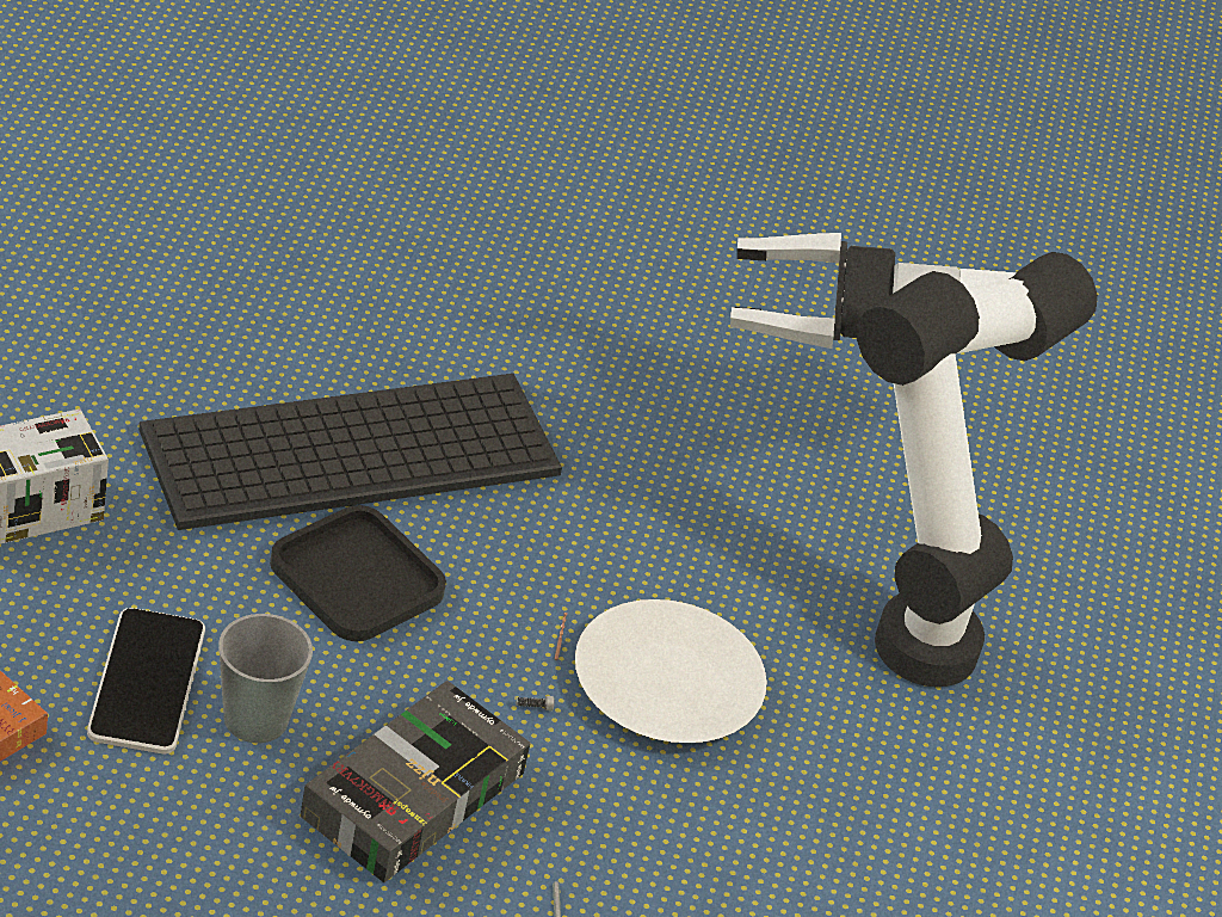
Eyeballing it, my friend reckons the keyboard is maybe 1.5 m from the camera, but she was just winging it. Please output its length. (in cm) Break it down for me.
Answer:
Depth ≈ 277.7 cm
Edges: (156, 476), (539, 421)
Size in the image = √((539 − 156)² + (476 − 421)²) = 387 px
Focal length ≈ 3100 px
Physical size = depth × size in the image / focal length = 277.7 × 387 / 3100 = 34.7 cm
